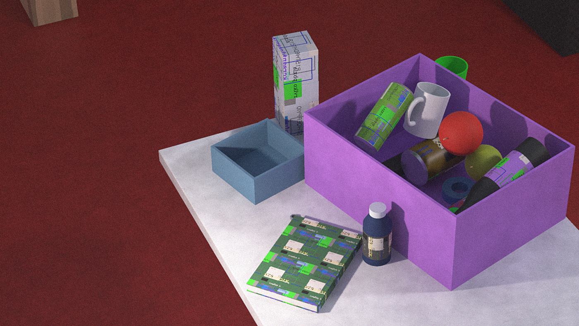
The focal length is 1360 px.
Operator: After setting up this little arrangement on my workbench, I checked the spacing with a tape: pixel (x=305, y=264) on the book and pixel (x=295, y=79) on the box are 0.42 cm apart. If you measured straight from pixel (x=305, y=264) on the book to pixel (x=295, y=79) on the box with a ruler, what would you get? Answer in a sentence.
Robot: 0.42 cm can't be right. It looks like about 0.42 metres.
